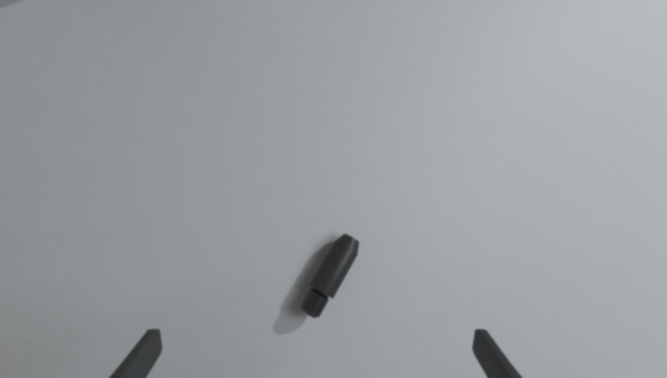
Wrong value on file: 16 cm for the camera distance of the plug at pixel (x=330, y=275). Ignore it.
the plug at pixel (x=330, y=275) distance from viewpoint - 19 cm
